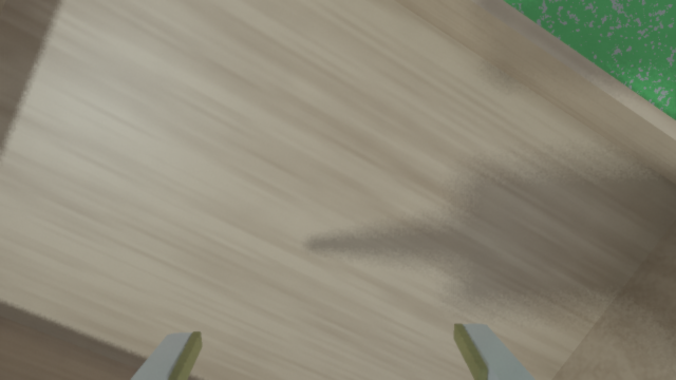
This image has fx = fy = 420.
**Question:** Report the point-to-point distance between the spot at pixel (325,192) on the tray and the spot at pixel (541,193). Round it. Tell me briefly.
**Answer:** My estimate is 9 cm.

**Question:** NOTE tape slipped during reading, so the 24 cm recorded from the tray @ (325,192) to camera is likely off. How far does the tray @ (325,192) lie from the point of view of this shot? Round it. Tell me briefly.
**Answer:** Approximately 16 cm.

